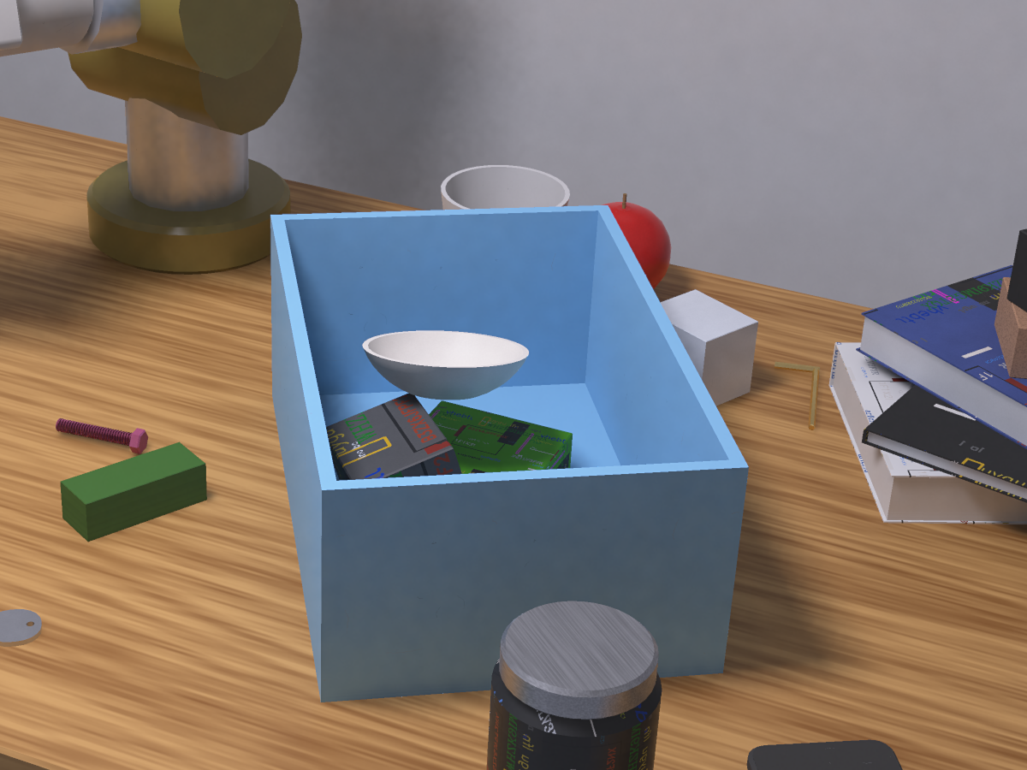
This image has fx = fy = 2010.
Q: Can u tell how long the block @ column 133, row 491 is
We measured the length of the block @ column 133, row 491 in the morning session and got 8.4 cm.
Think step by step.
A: Physical span = 8.4 cm, as given
Answer: 8.4 cm
